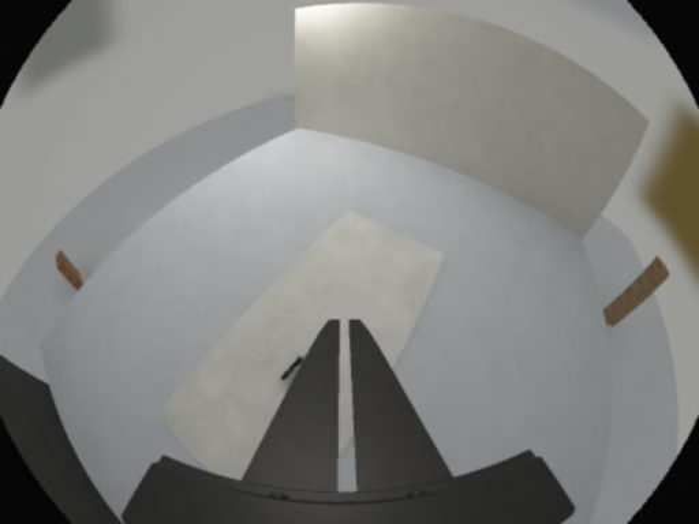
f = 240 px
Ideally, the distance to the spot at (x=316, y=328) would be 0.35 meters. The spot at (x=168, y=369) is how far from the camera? 0.245 meters
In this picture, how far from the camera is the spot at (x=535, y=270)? 0.42 meters
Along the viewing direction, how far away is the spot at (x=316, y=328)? 0.314 meters
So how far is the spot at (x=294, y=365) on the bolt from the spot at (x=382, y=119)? 0.738 meters
